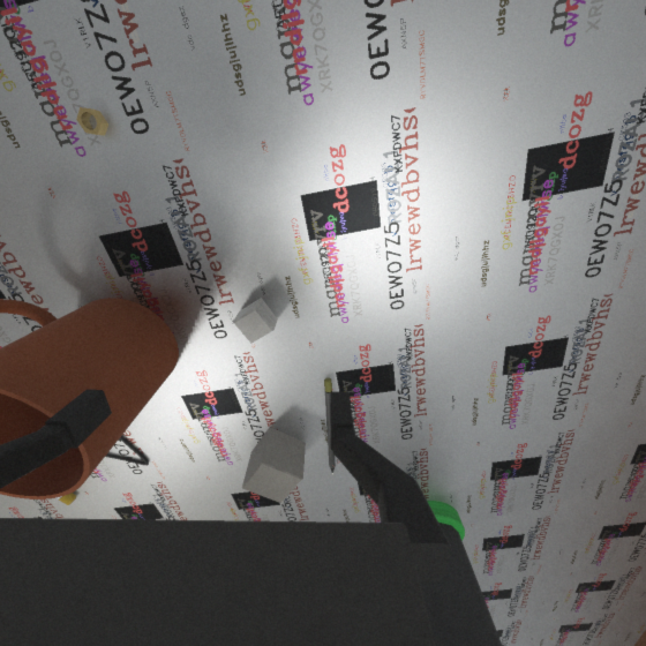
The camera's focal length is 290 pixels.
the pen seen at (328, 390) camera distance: 10.4 inches.
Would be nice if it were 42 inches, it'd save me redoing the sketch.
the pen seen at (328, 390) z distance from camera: 10.4 inches.
